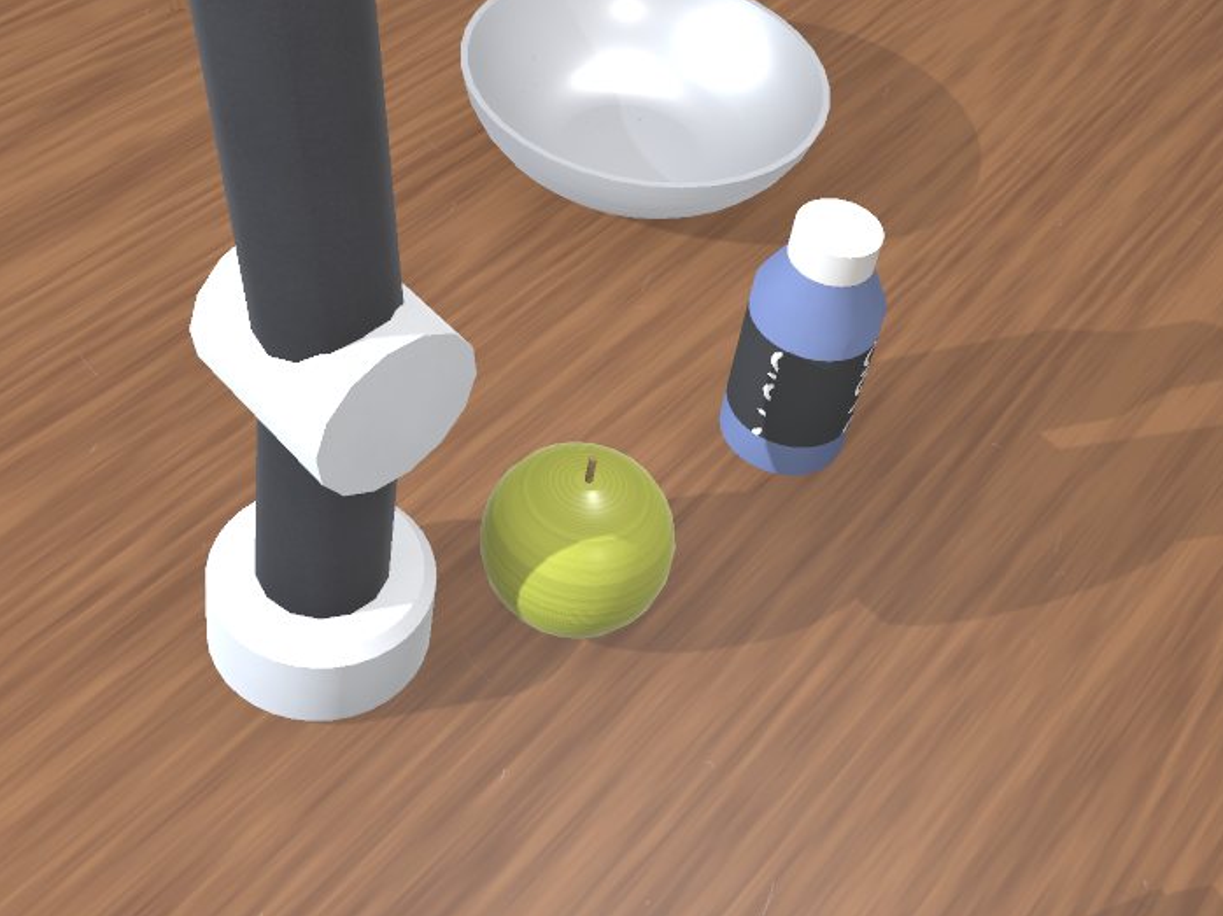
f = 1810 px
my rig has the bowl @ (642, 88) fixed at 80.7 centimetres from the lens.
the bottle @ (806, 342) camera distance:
60.8 centimetres
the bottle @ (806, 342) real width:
4.5 centimetres
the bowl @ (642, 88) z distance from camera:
80.7 centimetres
